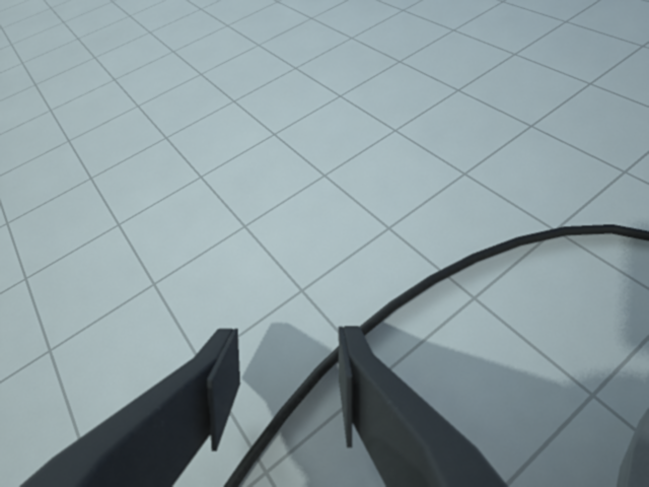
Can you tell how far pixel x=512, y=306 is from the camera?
Estimated at 0.168 m.
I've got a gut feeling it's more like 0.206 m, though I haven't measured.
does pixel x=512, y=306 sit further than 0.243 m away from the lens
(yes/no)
no
